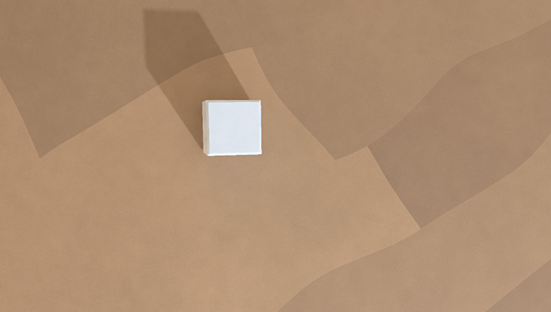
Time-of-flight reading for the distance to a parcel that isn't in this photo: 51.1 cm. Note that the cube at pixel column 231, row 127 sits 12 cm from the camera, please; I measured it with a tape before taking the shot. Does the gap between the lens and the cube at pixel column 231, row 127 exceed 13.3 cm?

no

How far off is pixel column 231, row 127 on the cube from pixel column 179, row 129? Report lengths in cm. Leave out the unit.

1.9

